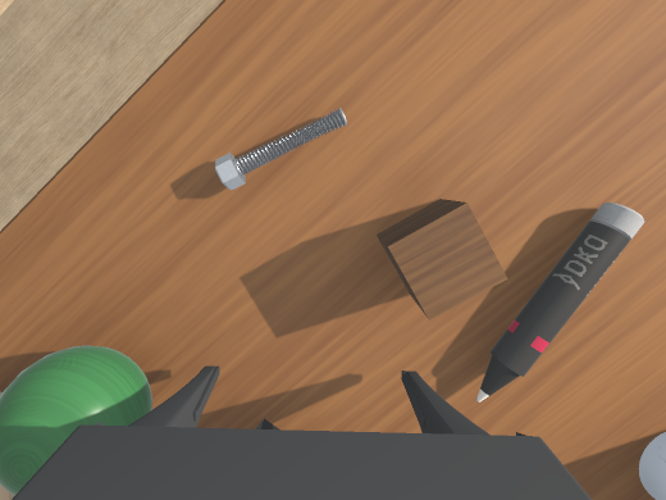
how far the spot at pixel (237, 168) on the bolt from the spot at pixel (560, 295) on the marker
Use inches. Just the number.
6
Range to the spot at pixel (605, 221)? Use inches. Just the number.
6
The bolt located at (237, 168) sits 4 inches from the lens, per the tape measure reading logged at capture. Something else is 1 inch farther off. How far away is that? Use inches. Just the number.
5
